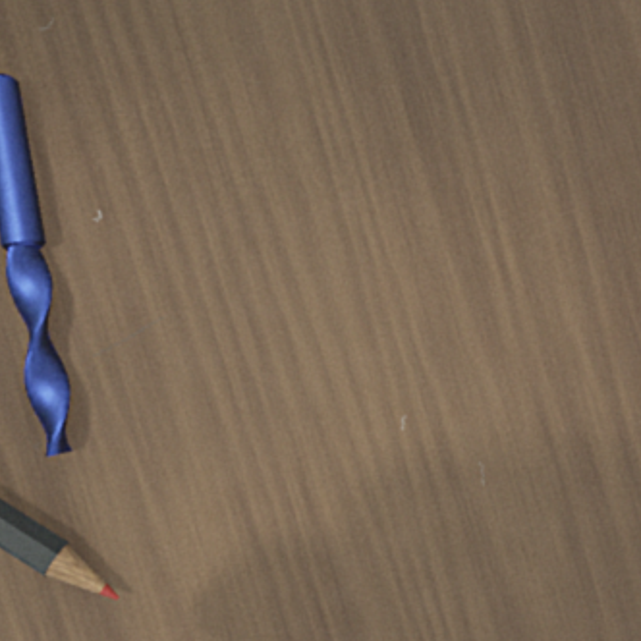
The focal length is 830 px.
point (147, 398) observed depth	17.5 cm
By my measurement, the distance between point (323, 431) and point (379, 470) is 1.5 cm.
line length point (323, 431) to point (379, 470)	1.5 cm
